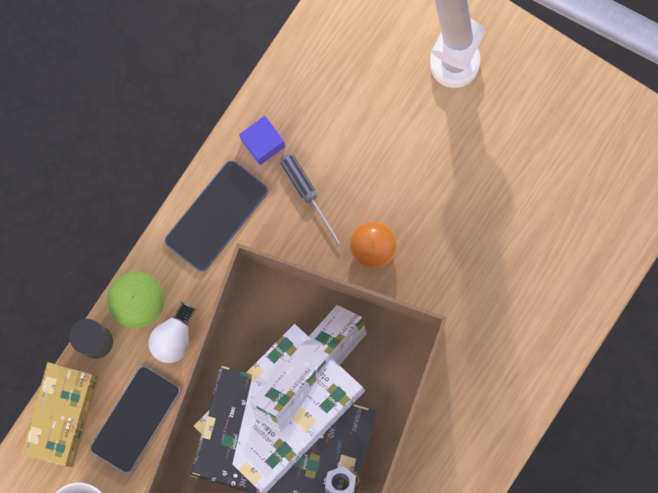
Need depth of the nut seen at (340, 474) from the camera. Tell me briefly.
2.58 m, roughly.
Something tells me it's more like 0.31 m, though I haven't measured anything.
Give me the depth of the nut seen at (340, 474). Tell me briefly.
2.58 m.
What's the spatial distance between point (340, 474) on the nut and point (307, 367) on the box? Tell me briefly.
My estimate is 0.15 m.
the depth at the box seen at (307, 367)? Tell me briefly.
The depth is 2.59 m.
